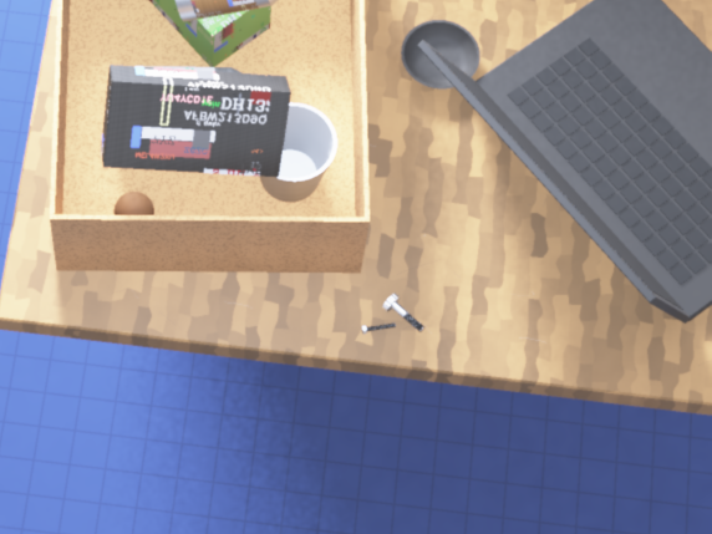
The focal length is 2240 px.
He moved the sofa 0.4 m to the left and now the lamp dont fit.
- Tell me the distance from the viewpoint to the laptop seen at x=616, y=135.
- roughly 2.26 m
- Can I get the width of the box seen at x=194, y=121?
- roughly 0.1 m
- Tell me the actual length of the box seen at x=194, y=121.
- roughly 0.17 m
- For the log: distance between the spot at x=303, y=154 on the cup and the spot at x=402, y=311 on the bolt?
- roughly 0.2 m
